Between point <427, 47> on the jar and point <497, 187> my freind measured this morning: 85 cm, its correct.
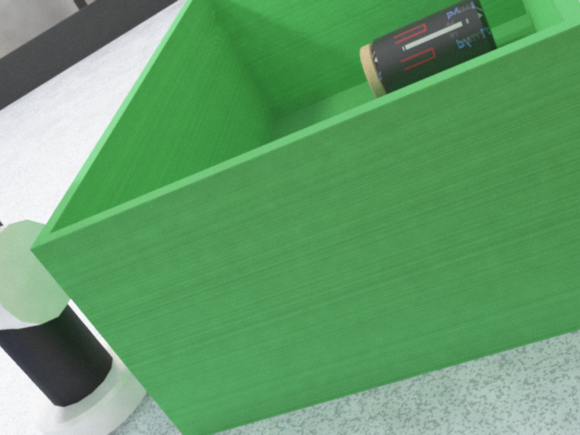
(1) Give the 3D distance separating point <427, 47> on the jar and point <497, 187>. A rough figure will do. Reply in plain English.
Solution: It's 85 cm, as stated.
